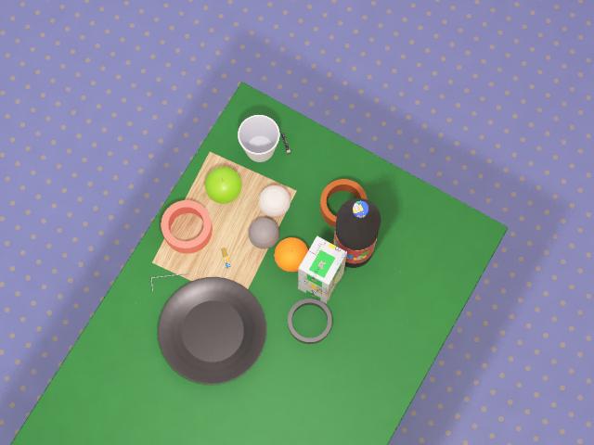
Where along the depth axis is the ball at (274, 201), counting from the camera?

8.4 ft

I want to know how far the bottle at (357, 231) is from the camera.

7.7 ft

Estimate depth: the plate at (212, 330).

8.4 ft

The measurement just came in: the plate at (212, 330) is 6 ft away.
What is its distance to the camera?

6 ft

